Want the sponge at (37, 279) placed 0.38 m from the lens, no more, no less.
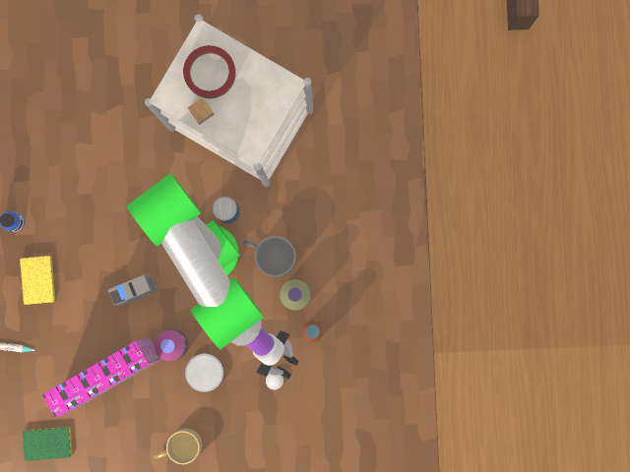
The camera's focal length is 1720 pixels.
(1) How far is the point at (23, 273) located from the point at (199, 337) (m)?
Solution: Approx. 0.42 m
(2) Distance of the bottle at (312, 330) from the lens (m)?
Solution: Approx. 3.69 m
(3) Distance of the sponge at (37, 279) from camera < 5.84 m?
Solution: Yes
